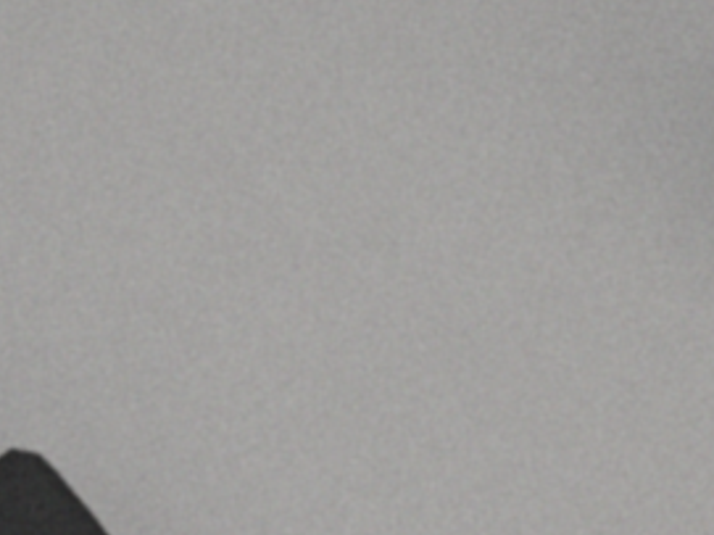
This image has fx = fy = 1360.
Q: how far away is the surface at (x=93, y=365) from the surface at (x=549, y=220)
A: 3 inches.
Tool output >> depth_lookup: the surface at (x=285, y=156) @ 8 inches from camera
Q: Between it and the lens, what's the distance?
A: 8 inches.
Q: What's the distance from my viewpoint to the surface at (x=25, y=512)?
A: 6 inches.
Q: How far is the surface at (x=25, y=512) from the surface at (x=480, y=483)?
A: 2 inches.
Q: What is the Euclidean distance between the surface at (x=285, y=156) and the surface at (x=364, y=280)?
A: 1 inch.
